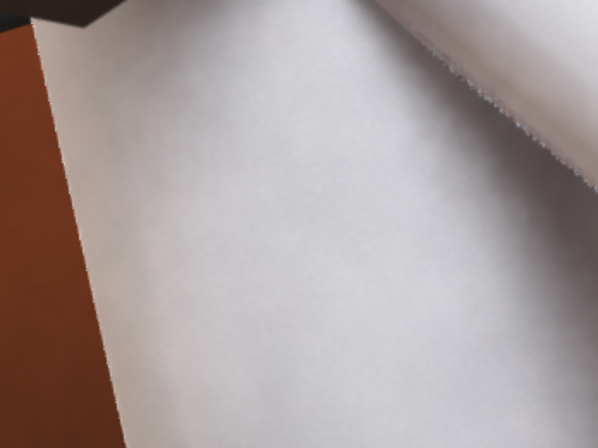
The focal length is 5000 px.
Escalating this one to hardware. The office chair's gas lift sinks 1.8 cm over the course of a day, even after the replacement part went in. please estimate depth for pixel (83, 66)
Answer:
73.2 cm.
